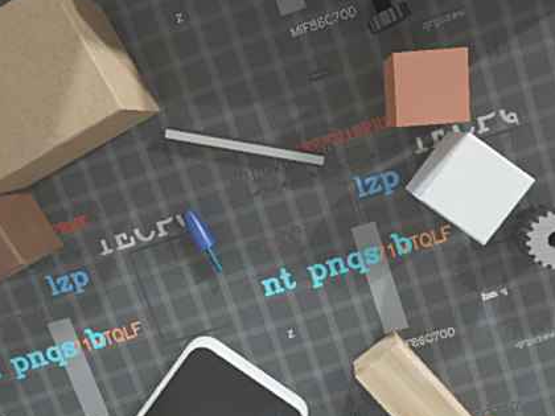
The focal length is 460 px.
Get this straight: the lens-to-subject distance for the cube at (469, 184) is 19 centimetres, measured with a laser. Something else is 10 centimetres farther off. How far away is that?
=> 29 centimetres
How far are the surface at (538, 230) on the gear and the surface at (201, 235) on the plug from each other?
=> 16 centimetres
